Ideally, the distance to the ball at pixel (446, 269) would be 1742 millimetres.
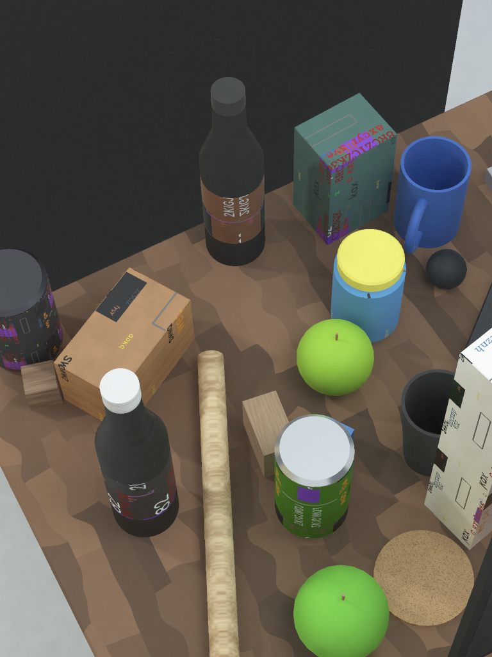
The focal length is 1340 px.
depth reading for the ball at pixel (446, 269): 1285 millimetres
